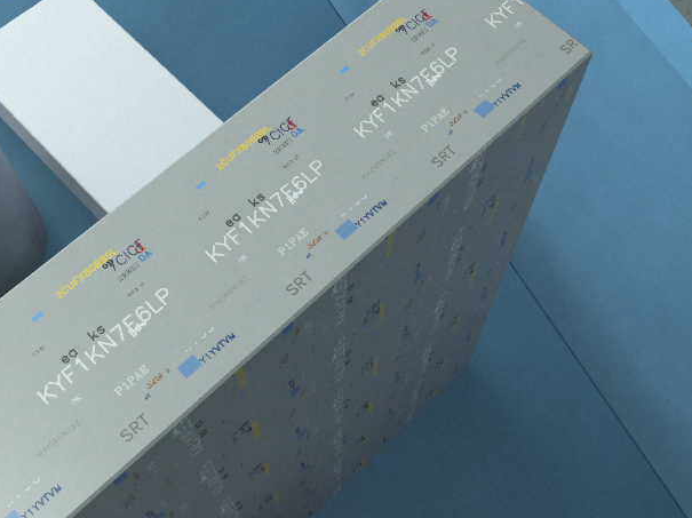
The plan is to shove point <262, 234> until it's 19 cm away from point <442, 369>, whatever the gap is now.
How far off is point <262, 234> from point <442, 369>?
About 24 cm
